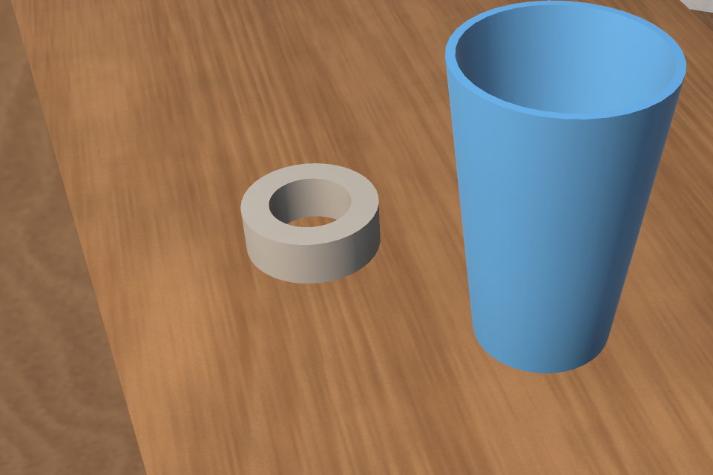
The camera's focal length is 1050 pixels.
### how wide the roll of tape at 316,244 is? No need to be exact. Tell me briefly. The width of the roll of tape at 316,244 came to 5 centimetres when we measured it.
5 centimetres wide.

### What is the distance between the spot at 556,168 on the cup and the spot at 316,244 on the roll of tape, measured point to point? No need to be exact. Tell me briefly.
Straight line: 12 centimetres.

